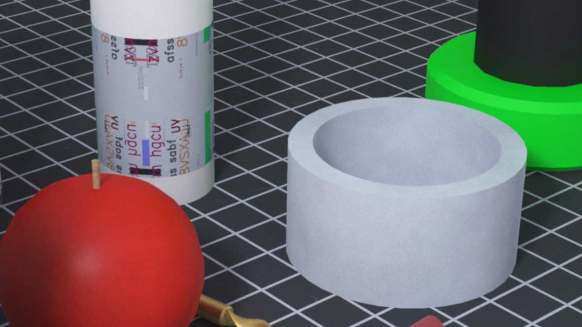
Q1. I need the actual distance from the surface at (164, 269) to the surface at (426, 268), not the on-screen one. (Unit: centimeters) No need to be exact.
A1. 11 centimeters

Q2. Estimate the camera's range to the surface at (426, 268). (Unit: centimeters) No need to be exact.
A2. 52 centimeters

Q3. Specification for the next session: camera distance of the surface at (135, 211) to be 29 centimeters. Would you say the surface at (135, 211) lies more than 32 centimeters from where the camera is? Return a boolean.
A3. True

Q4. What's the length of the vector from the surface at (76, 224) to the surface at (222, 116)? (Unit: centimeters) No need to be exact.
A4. 24 centimeters

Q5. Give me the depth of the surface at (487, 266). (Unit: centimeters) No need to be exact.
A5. 53 centimeters

